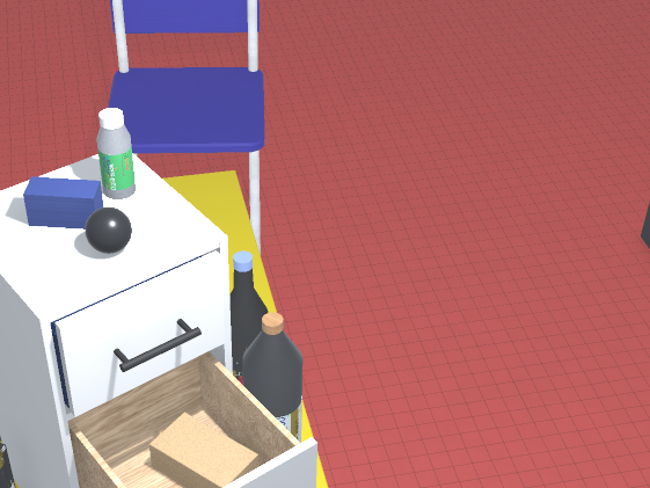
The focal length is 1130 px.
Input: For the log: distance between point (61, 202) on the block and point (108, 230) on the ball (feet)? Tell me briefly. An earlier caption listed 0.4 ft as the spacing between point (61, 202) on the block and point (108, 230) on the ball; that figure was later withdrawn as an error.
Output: About 0.3 ft, straight-line.
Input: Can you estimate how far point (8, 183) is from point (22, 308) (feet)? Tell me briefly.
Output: About 8 ft.
